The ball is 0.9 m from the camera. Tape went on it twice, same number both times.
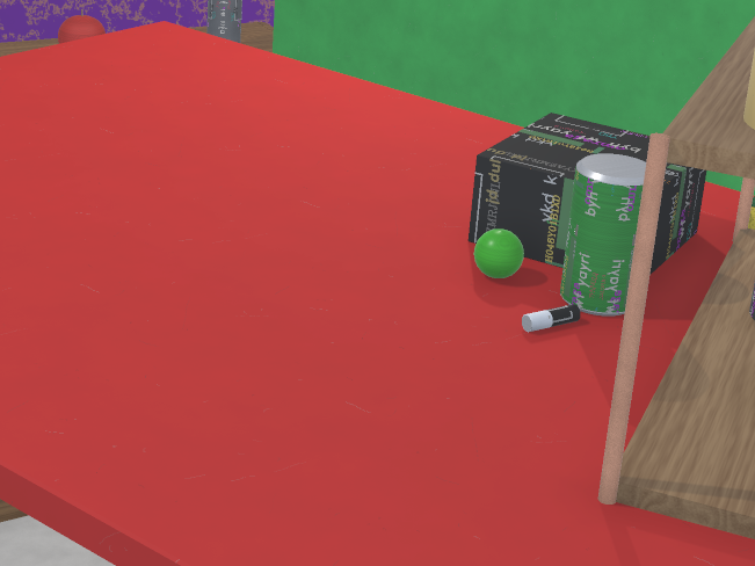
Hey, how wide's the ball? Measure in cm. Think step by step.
Distance = 90.0 cm (your figure)
Edge pixels: (474, 253), (523, 253)
Span in the image = 523 − 474 = 49 px
Focal length ≈ 1540 px
Real span = distance × span in the image ÷ focal length = 90.0 × 49 ÷ 1540 = 2.9 cm
